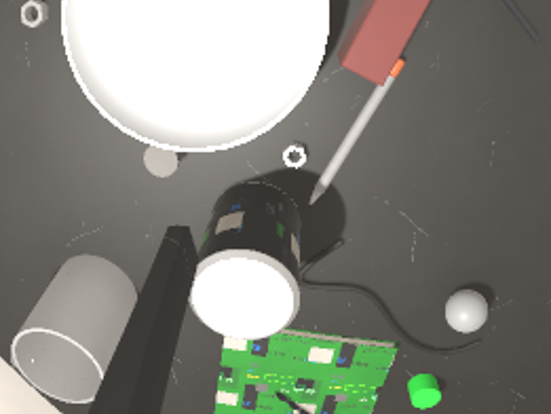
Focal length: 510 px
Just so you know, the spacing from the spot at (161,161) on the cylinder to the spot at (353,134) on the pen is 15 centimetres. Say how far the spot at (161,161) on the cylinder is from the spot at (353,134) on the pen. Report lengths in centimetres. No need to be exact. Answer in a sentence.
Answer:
The straight-line distance between the spot at (161,161) on the cylinder and the spot at (353,134) on the pen is 15 centimetres.
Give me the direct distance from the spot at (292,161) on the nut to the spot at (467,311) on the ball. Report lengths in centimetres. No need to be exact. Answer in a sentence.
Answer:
The Euclidean distance from the spot at (292,161) on the nut to the spot at (467,311) on the ball measures 20 centimetres.
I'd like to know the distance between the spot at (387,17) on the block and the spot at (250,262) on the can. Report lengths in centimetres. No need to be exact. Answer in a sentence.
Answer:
The segment joining the spot at (387,17) on the block and the spot at (250,262) on the can has a length of 18 centimetres.
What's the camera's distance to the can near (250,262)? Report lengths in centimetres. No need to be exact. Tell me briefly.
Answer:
The can near (250,262) sits 32 centimetres from the camera.
